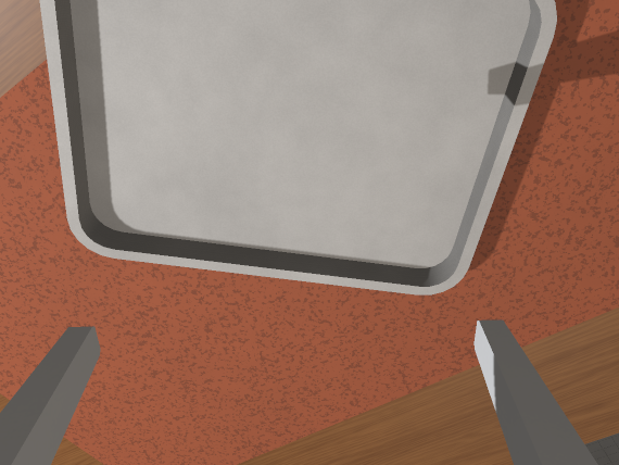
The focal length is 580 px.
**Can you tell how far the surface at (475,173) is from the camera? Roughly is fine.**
12 inches.

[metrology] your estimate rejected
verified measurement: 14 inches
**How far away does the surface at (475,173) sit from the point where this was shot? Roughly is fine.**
14 inches.

